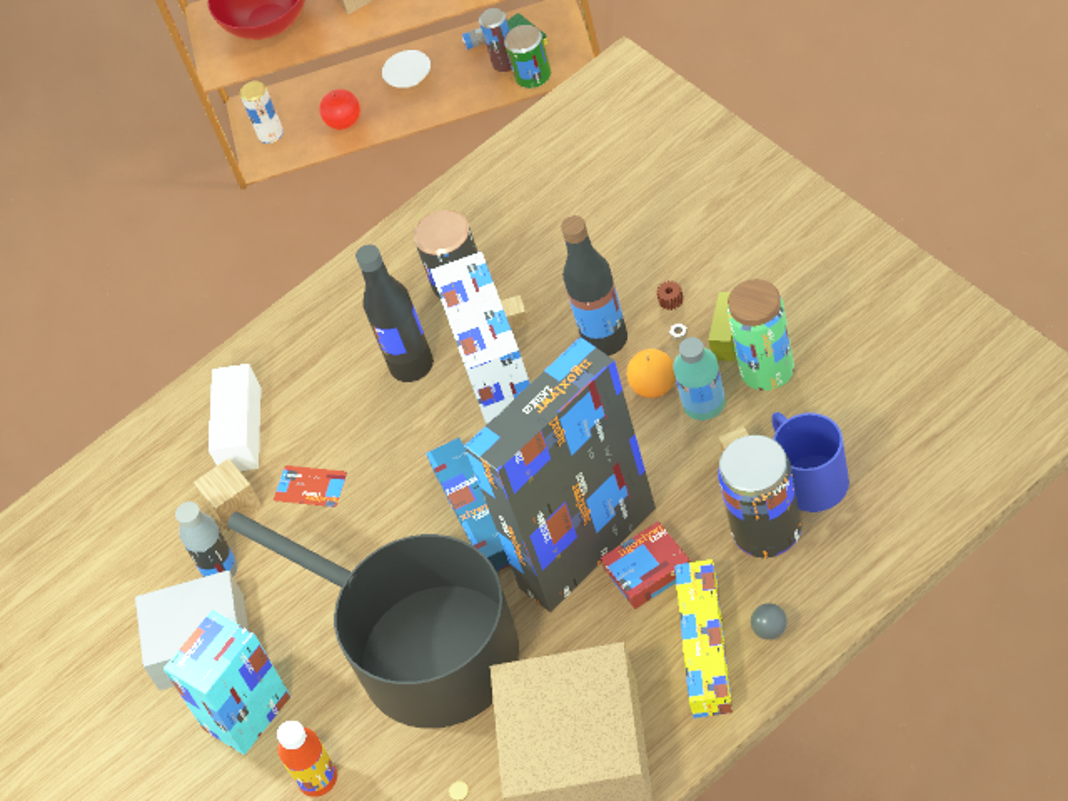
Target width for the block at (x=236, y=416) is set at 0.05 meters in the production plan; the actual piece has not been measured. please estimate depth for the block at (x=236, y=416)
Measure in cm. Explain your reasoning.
Real span ≈ 6.3 cm
Edges: (211, 417), (259, 417)
Apparent span = 259 - 211 = 48 px
Focal length ≈ 2340 px
Distance from the camera = focal length × real span / apparent span = 2340 × 6.3 / 48 = 307.1 cm
